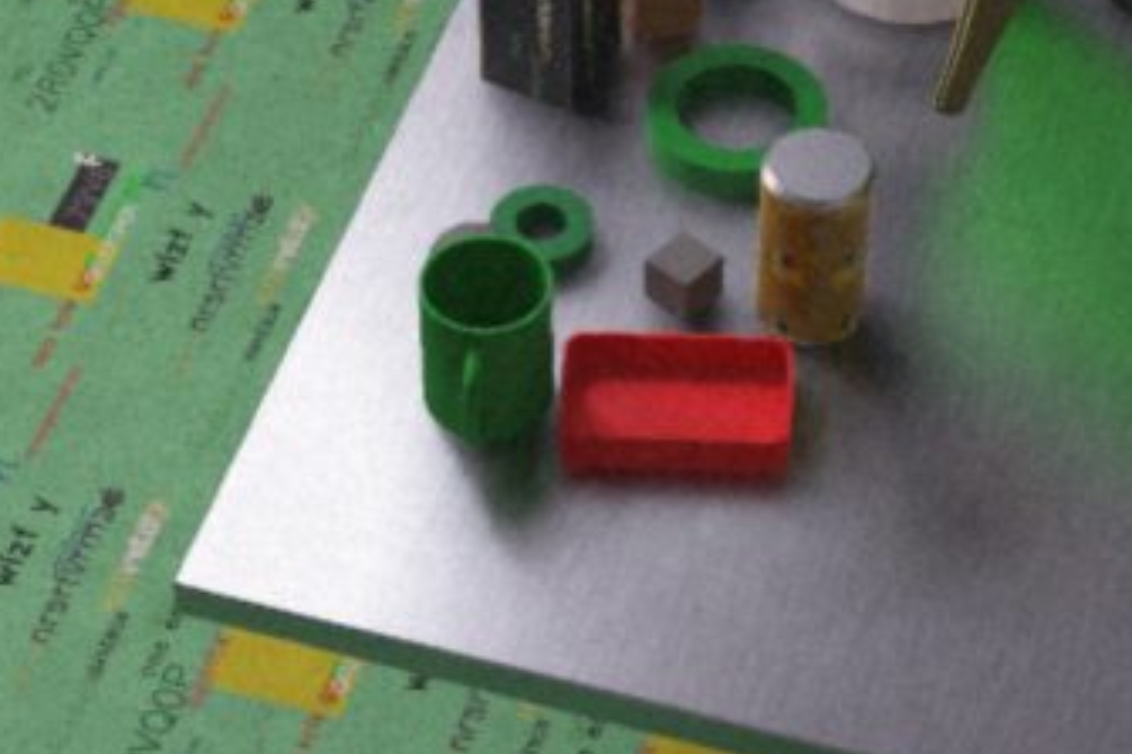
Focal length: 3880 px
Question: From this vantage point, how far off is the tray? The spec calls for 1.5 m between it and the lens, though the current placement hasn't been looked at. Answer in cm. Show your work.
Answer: Physical span ≈ 13.3 cm
Edge pixels: (562, 398), (789, 405)
Span in the image = √((789 - 562)² + (405 - 398)²) = 227 px
Distance = focal length × physical span / span in the image = 3880 × 13.3 / 227 = 227.3 cm
